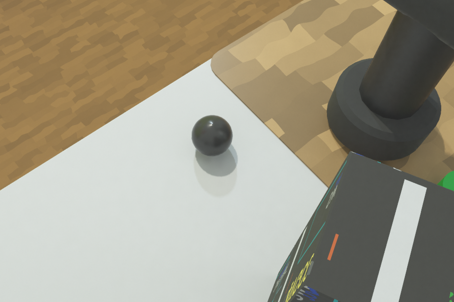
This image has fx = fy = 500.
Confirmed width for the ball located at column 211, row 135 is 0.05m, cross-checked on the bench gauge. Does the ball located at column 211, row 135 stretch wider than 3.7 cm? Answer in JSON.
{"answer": true}
